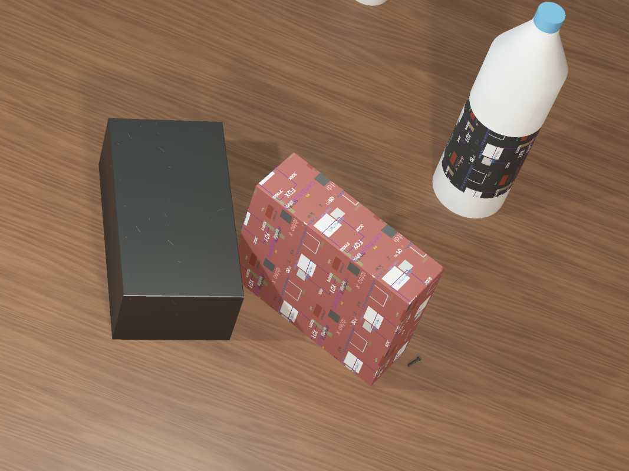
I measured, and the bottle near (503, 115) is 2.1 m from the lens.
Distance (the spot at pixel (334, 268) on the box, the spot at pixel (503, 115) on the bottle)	0.27 m
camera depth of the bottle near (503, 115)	2.1 m
